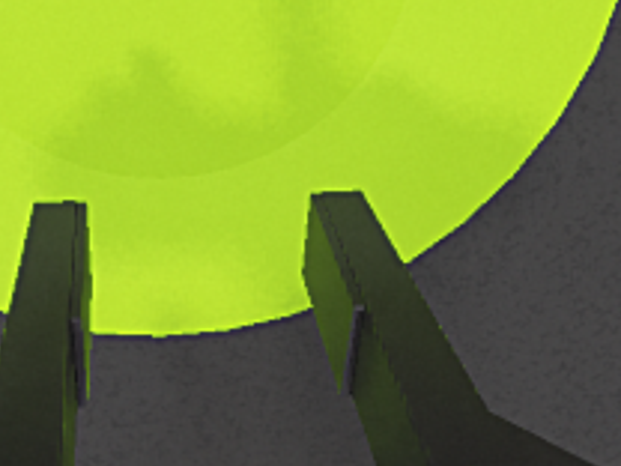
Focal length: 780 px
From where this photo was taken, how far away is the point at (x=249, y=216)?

approx. 238 millimeters

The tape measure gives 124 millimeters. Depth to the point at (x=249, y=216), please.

124 millimeters

